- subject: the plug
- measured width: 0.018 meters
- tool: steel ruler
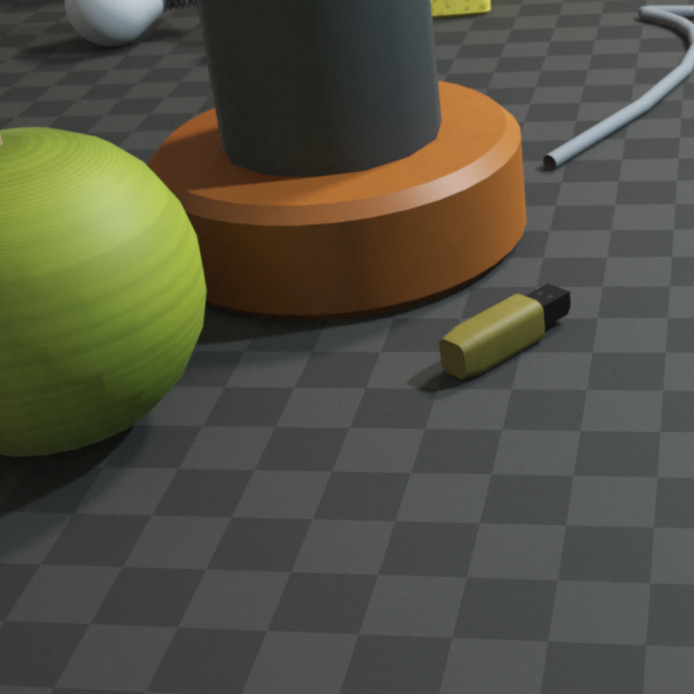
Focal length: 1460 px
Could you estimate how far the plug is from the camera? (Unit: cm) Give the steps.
Actual size = 1.8 cm (given)
Endpoints: (493, 306), (518, 351)
Apparent size = √((518 - 493)² + (351 - 306)²) = 51 px
Distance from the camera = focal length · actual size / apparent size = 1460 · 1.8 / 51 = 51.5 cm
